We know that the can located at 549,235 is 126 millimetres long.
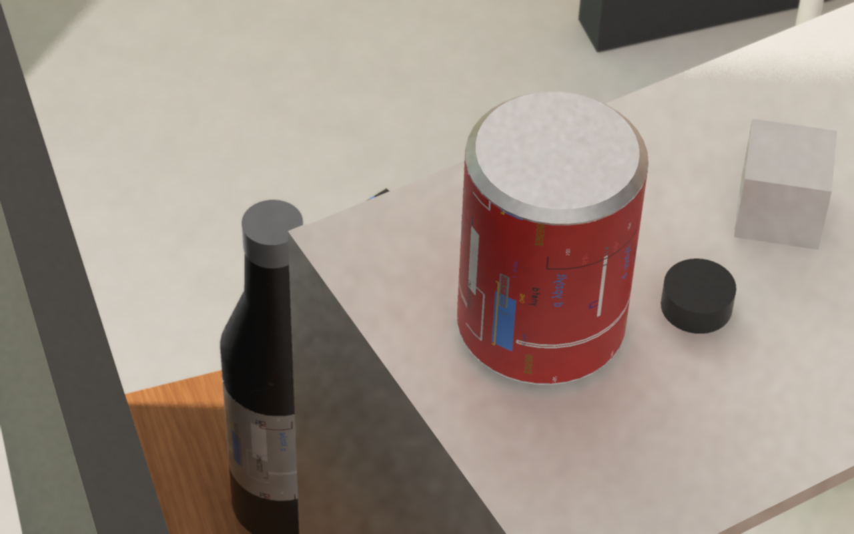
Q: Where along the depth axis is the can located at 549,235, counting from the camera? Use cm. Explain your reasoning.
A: Actual span = 12.6 cm (given)
Endpoints: (543, 384), (560, 92)
Span in pixels = sqrt((560 - 543)**2 + (384 - 92)**2) = 292 px
Focal length ~ 2220 px
Depth = focal length * actual span / span in pixels = 2220 * 12.6 / 292 = 95.8 cm
